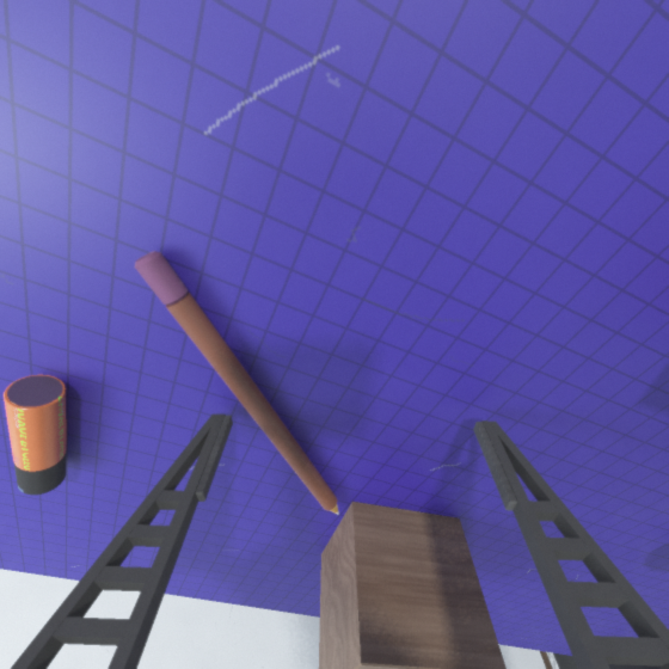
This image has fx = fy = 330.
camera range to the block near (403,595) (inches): 5
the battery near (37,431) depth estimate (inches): 4.1
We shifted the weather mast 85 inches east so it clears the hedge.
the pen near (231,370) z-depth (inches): 3.9
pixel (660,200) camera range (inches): 3.1
